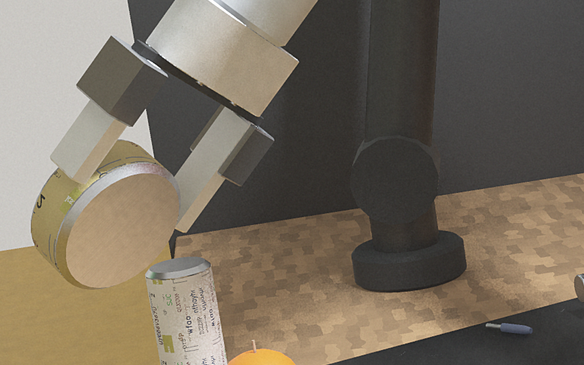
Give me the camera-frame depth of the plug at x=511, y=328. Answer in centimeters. 143.9
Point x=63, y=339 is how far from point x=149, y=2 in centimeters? 269.1
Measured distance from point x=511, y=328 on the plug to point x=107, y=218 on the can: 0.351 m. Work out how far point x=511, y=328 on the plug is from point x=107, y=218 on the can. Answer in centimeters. 35.1
